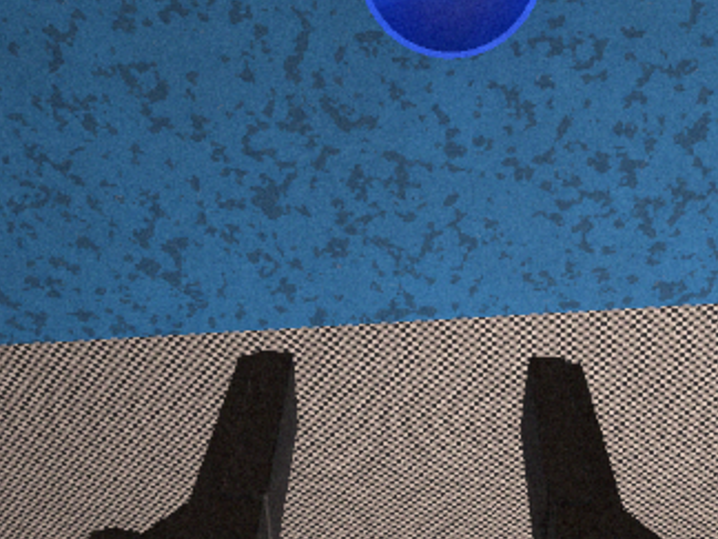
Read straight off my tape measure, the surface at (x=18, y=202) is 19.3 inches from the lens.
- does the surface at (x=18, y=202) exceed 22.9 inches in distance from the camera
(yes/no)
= no
